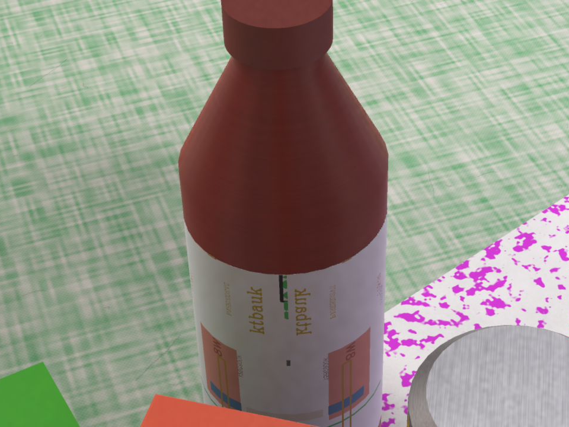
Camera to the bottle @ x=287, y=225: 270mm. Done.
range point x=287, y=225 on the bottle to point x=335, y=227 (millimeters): 11
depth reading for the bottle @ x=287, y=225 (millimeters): 270
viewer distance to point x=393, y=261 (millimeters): 399
